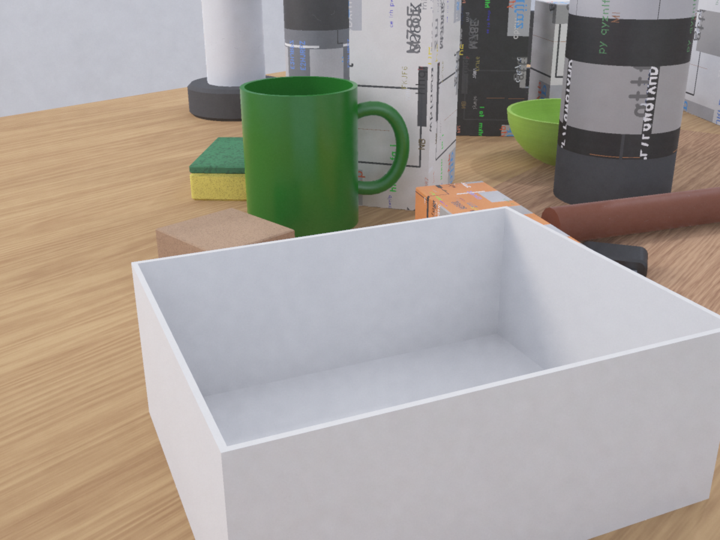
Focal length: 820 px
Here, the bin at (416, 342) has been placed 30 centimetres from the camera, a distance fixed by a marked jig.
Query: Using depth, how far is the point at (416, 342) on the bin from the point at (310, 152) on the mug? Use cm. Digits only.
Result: 14
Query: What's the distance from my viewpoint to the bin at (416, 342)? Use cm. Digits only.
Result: 30
